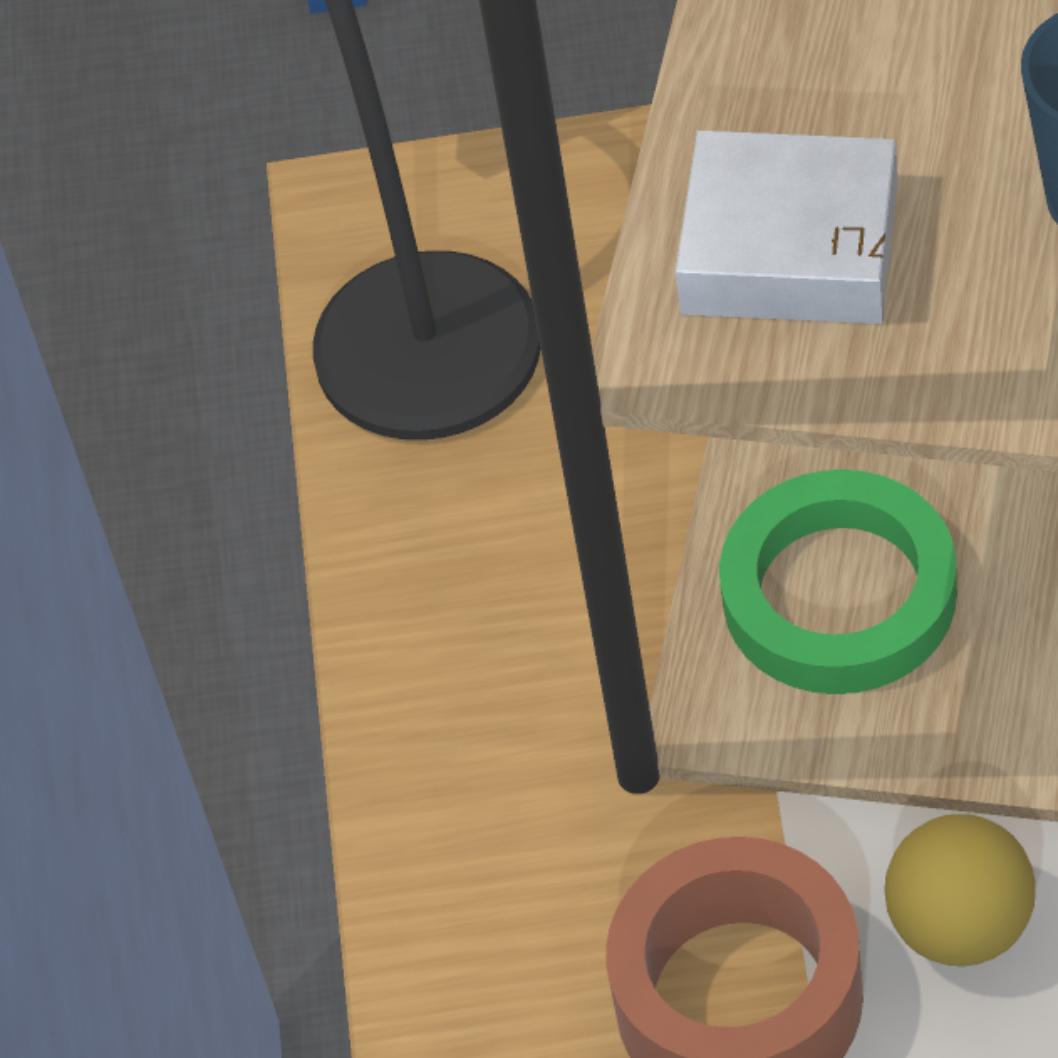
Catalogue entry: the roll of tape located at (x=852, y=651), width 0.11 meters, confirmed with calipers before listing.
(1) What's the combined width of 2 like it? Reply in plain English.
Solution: Going by the figure you gave, it's 0.22 meters.
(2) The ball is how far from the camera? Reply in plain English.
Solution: The depth is 1.58 meters.
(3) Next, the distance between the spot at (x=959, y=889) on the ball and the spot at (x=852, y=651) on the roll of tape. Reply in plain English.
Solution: 0.15 meters
